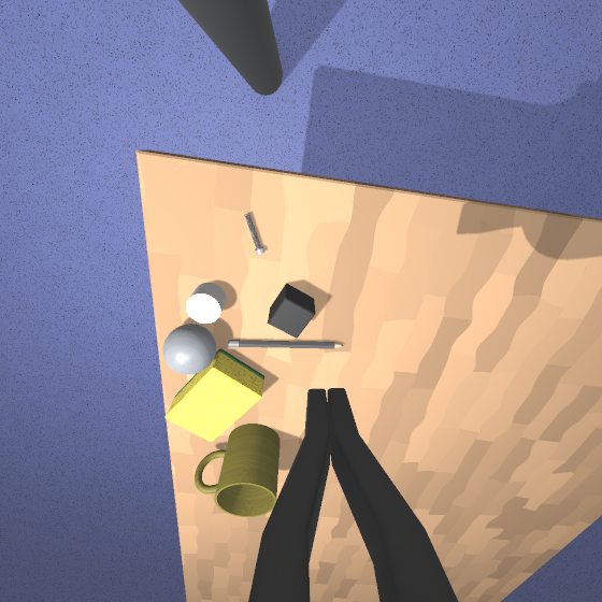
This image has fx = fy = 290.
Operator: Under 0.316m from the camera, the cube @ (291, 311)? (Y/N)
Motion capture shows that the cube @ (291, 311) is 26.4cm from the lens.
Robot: Y
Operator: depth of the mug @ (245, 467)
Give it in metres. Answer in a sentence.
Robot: Along the camera's viewing axis, the mug @ (245, 467) is 0.33m out.
